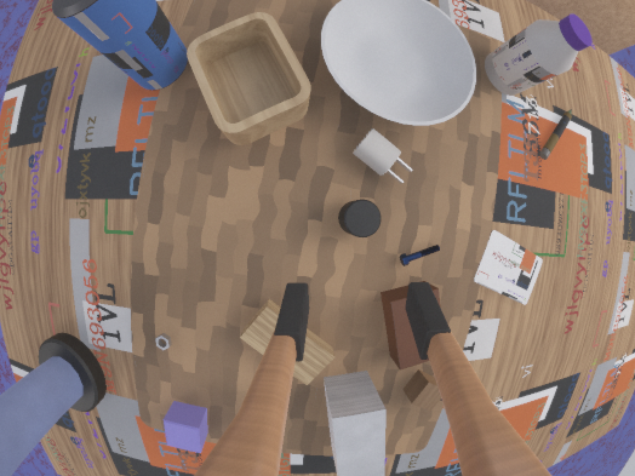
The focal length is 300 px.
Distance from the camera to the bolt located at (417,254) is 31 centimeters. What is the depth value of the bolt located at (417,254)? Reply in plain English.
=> The distance from the camera to the bolt located at (417,254) is 31 centimeters.
